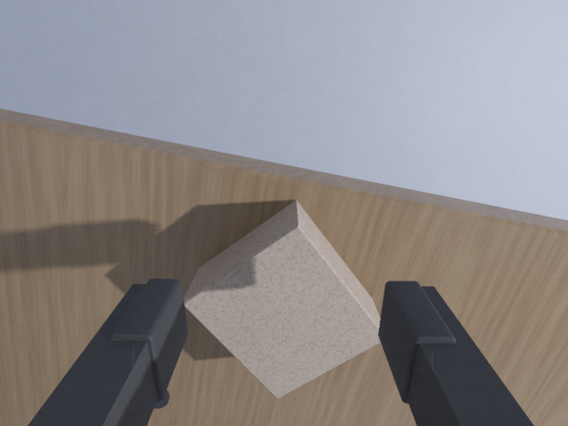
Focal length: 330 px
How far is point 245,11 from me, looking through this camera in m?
0.728
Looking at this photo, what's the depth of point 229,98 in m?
0.792
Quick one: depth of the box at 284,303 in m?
0.147
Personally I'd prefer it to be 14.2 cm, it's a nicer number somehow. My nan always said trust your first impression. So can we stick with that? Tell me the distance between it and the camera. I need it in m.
0.147
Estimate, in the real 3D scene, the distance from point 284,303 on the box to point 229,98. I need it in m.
0.728
